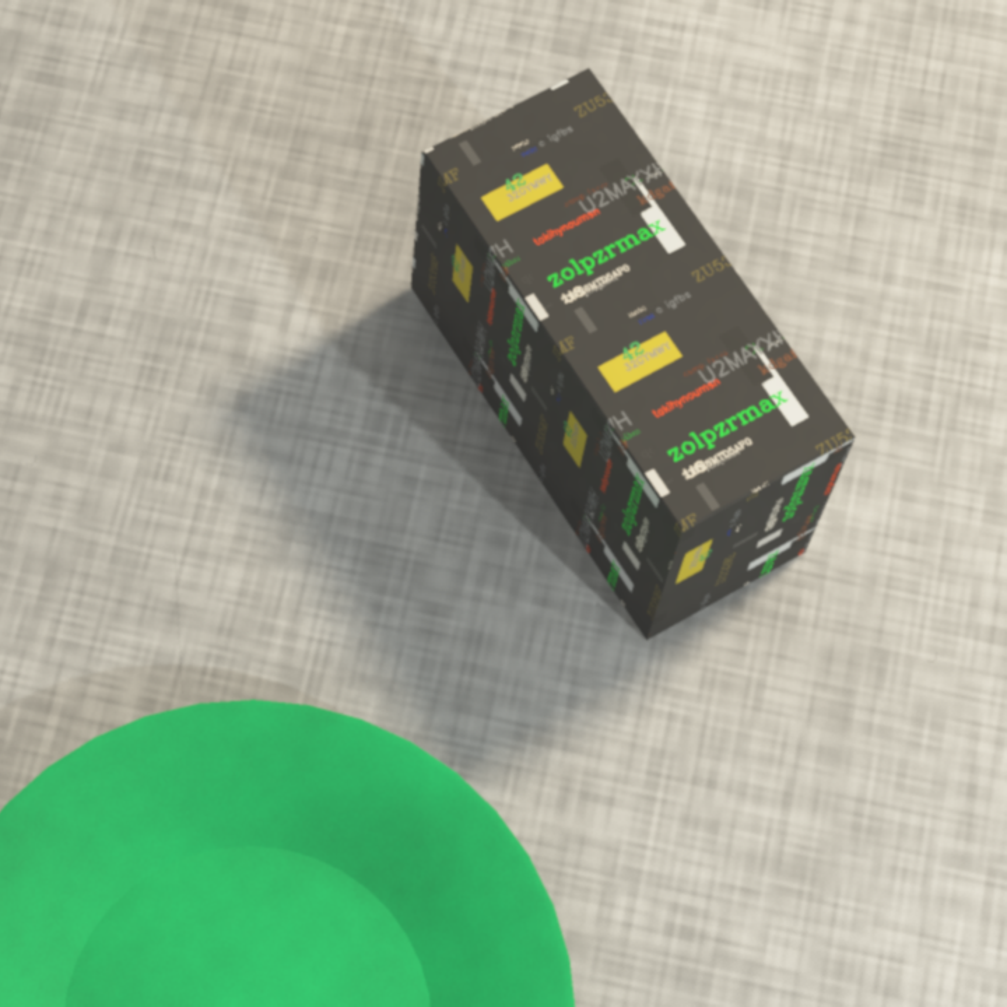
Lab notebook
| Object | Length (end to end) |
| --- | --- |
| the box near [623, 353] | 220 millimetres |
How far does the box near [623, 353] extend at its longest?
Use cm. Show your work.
Real size: about 22.0 cm (from the question)
So the length is 22.0 cm.
